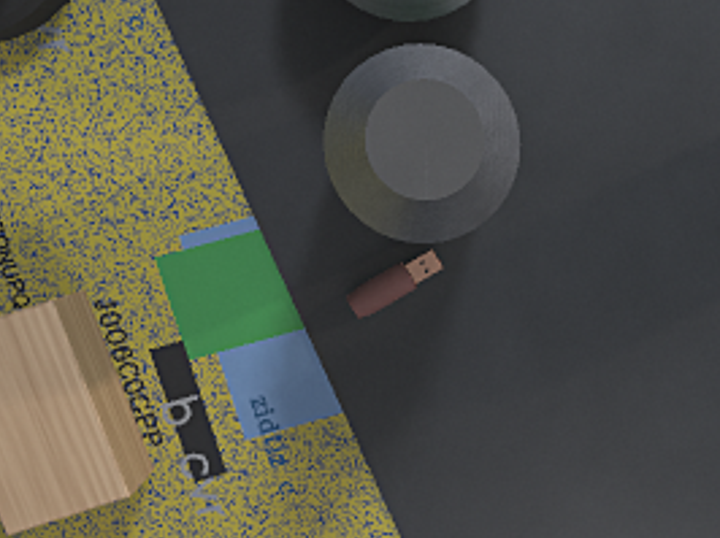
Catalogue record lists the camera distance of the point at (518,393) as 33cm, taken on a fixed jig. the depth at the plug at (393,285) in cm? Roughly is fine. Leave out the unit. 32
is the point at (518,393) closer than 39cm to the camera Yes.
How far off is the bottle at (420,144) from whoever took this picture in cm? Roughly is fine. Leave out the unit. 22
